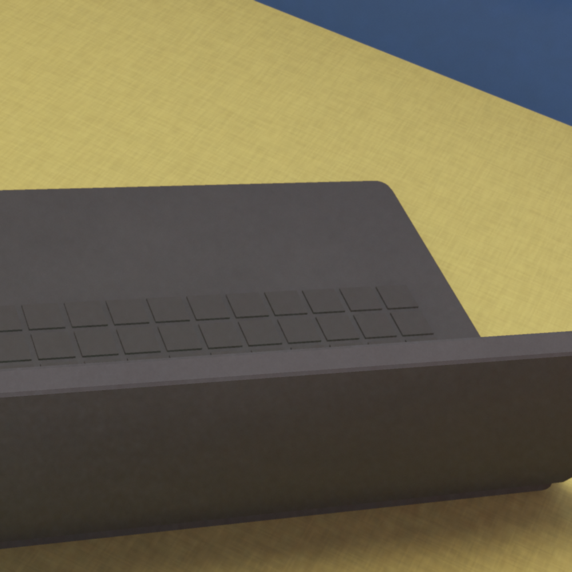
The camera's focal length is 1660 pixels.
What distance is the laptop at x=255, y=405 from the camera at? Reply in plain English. 0.499m or so.
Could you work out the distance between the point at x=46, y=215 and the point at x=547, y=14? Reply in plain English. Around 0.329m.
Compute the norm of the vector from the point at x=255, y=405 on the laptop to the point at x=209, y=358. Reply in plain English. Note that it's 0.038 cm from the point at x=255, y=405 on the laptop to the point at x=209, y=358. About 0.038m, going by the photo. Is 0.038 cm a typo?
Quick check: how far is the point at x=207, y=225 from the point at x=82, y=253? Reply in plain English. 0.069m or so.
